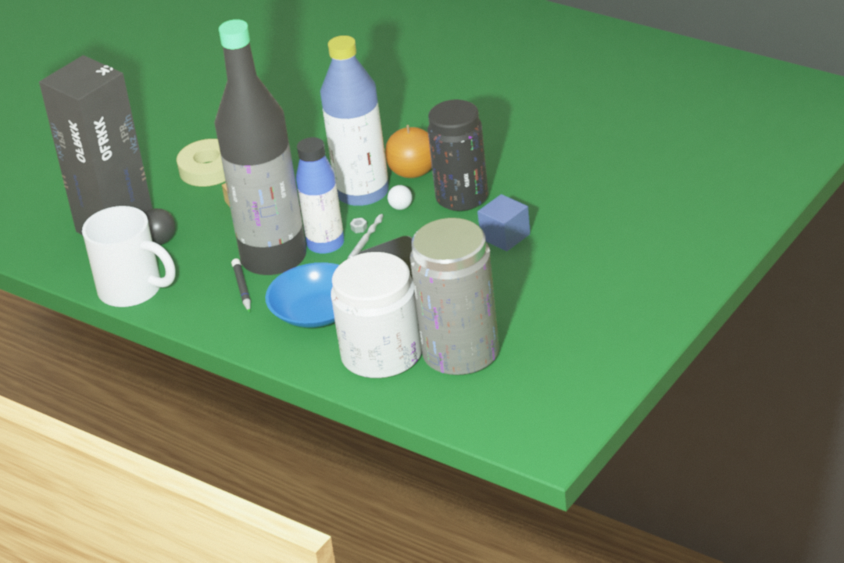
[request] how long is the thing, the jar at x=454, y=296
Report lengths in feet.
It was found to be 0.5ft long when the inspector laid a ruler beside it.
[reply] 0.5ft.
